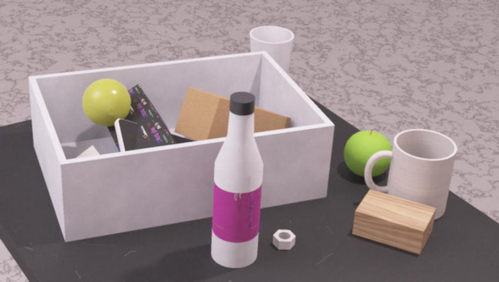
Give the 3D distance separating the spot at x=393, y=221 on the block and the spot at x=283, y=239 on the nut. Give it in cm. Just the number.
14.9
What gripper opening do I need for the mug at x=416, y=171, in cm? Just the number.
10.1
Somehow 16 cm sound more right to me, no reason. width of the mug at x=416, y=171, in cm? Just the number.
10.1
